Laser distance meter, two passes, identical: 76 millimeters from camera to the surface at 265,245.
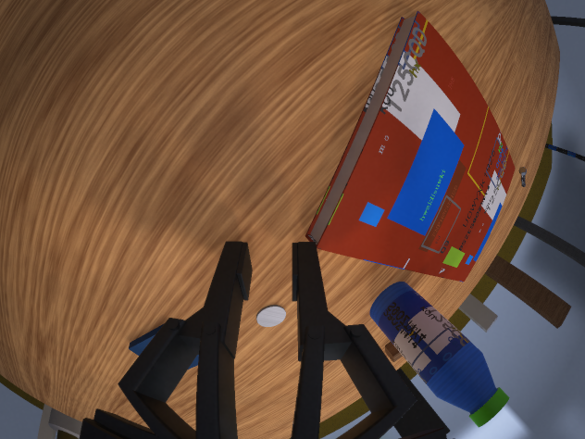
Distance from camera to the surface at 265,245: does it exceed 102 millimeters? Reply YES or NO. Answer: NO
